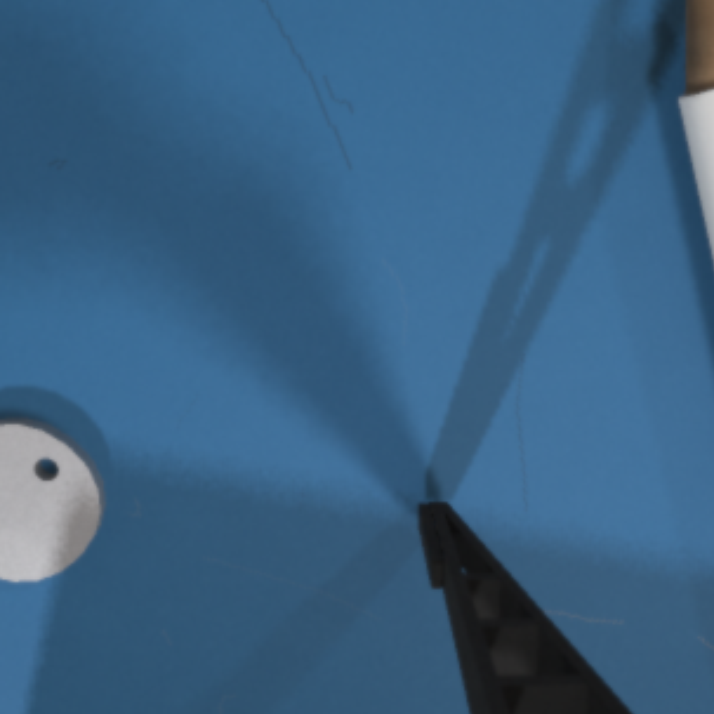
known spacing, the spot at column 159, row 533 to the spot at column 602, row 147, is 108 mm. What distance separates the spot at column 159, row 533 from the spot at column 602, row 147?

108 mm.

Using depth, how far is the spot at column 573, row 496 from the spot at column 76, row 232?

104 mm.

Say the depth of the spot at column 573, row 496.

165 mm.

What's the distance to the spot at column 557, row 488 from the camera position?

164 mm.

